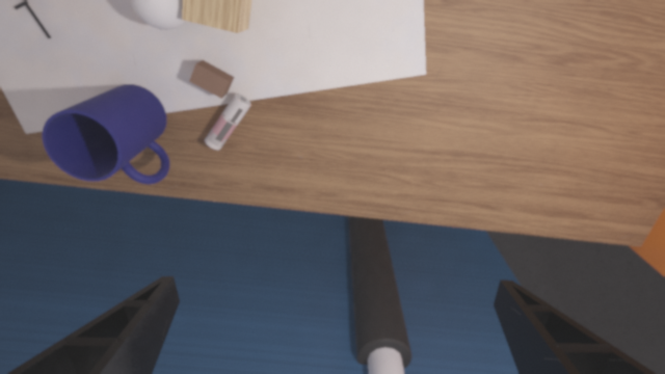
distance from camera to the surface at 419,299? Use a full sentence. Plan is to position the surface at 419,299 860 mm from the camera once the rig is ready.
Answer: The camera is separated from the surface at 419,299 by 779 mm.
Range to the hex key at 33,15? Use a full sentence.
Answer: The camera depth at the hex key at 33,15 is 403 mm.
